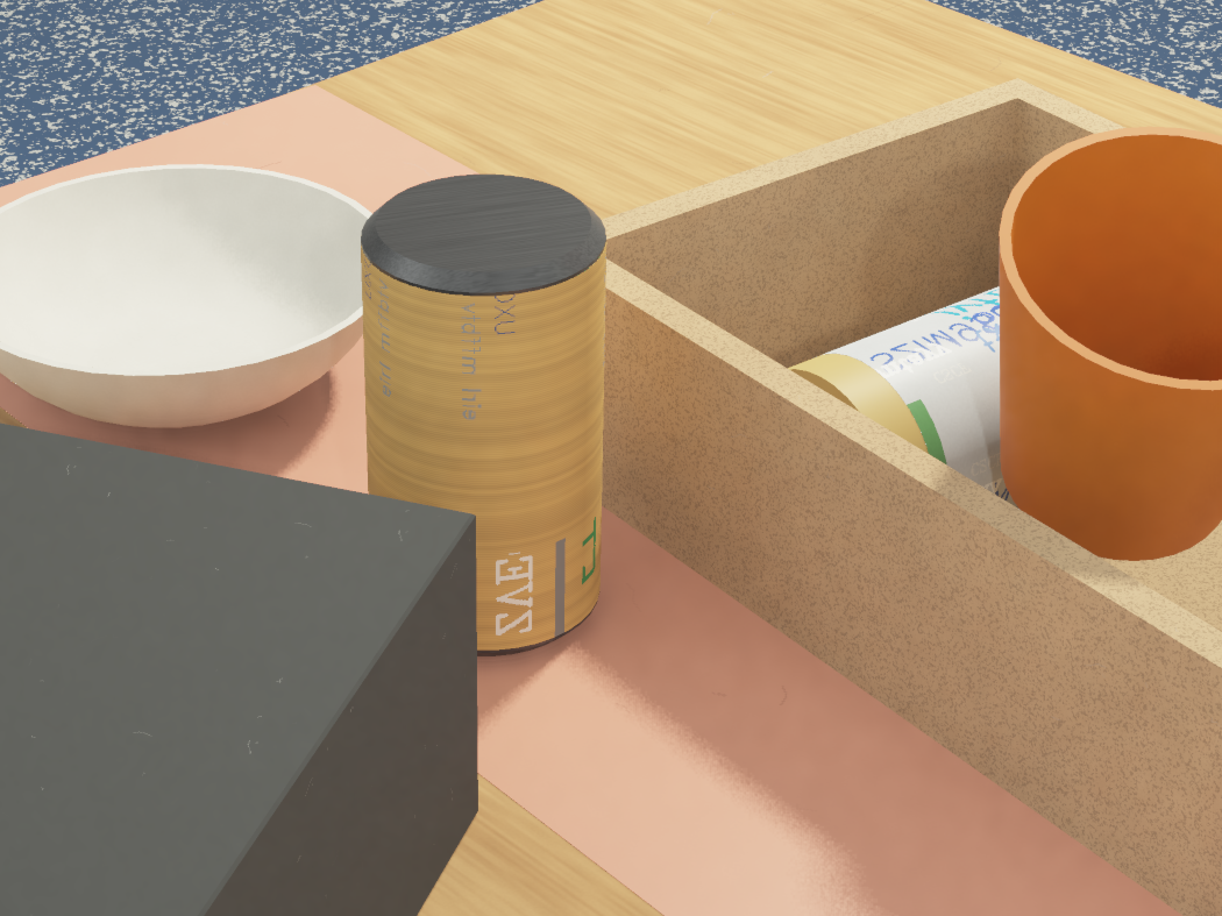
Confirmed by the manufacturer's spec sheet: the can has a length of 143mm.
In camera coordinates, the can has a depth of 825mm.
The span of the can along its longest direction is 143mm.
